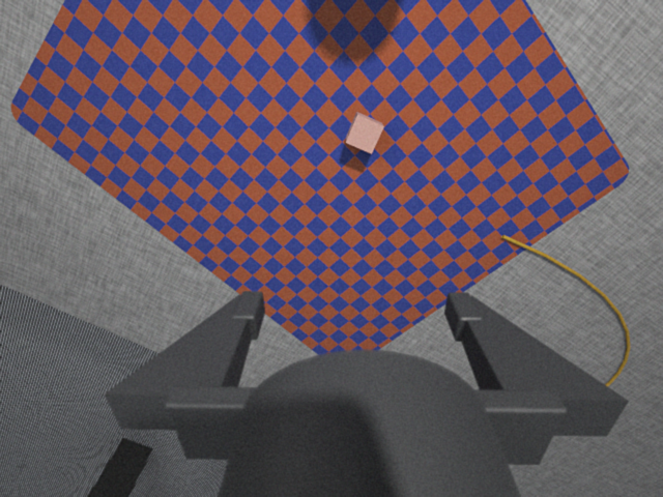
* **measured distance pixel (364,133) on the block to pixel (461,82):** 9 centimetres
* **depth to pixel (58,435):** 182 centimetres
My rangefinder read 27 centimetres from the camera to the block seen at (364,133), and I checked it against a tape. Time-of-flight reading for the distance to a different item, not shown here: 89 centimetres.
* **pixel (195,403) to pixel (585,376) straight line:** 10 centimetres
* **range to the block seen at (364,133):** 27 centimetres
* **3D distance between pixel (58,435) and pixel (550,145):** 244 centimetres
